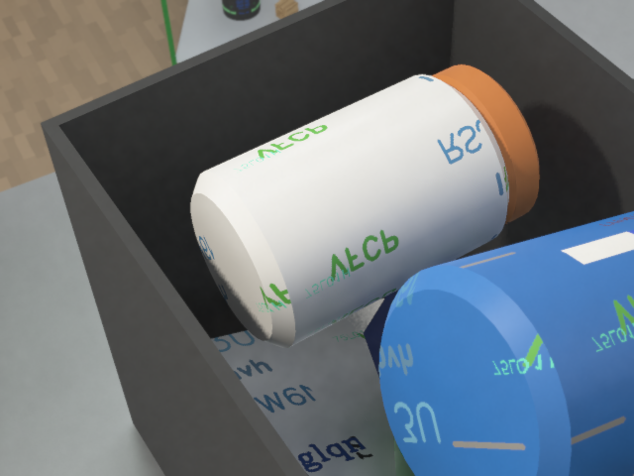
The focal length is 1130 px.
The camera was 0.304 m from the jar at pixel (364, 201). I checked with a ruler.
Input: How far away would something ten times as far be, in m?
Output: 3.04 m.
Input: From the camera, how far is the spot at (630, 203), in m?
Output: 0.353 m.
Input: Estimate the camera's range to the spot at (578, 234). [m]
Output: 0.273 m.
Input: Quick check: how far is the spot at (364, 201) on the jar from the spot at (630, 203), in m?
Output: 0.098 m.
